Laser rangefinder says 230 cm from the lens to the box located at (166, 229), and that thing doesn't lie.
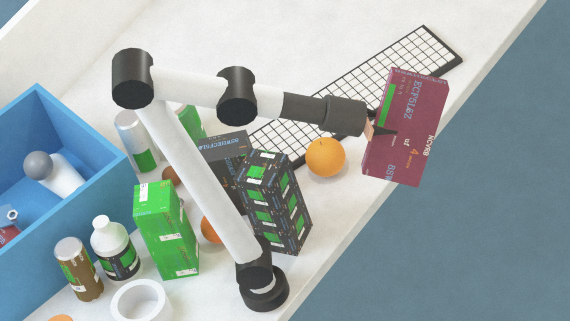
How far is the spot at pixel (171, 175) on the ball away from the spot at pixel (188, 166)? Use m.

0.36

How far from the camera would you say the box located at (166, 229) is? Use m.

2.3

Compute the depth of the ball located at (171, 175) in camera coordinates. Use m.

2.47

